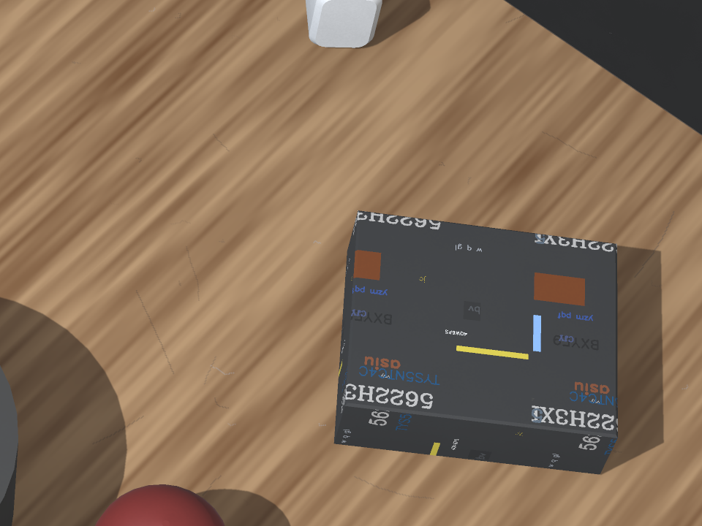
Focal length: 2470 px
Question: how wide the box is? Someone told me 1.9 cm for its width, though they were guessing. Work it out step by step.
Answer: Distance ≈ 80.2 cm
Endpoints: (342, 326), (617, 358)
Span in the image = √((617 − 342)² + (358 − 326)²) = 277 px
Real span = distance × span in the image ÷ focal length = 80.2 × 277 ÷ 2470 = 9.0 cm
